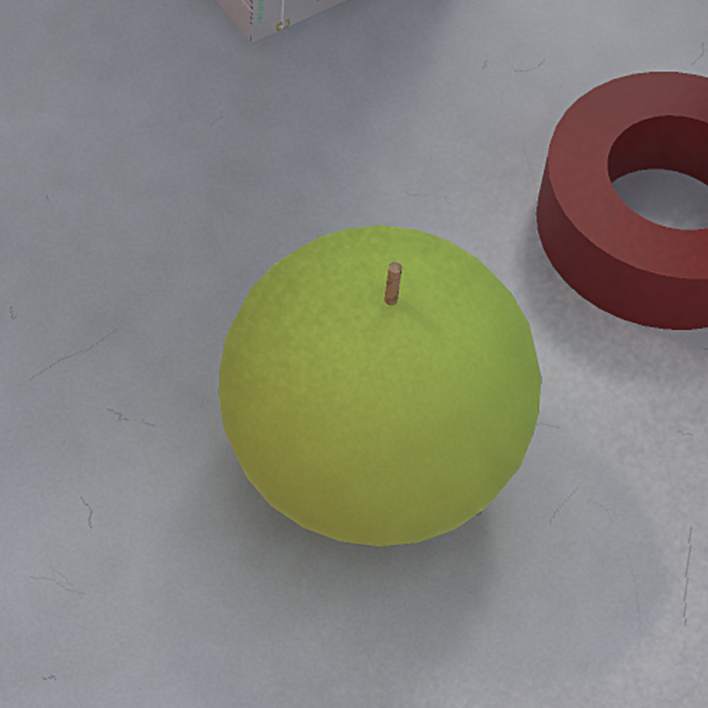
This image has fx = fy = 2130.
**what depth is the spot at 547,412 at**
45.2 cm

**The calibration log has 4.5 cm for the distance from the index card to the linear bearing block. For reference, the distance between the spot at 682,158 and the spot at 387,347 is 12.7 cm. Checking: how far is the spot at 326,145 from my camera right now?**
49 cm

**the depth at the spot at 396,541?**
41 cm

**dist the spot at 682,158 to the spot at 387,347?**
12.7 cm

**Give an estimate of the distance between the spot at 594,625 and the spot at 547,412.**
5.1 cm

